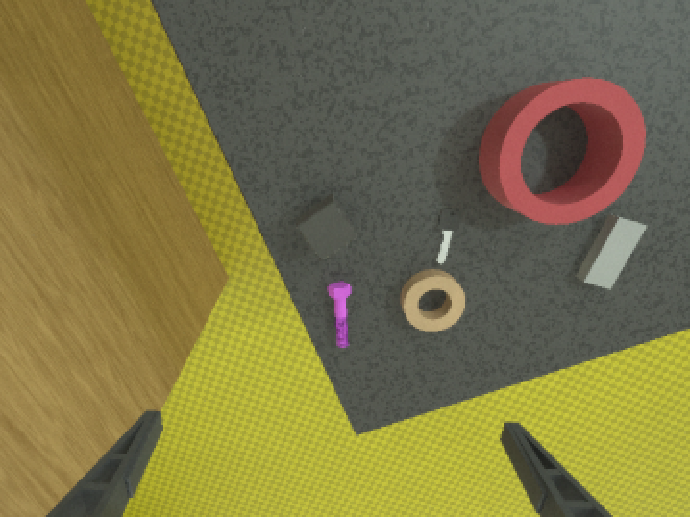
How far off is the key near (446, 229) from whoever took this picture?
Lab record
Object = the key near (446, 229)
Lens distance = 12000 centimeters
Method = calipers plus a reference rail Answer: About 43.6 centimeters, going by the photo. Is 12000 centimeters a typo?
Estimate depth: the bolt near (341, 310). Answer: 44.1 centimeters.
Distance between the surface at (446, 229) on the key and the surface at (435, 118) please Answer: 9.9 centimeters.
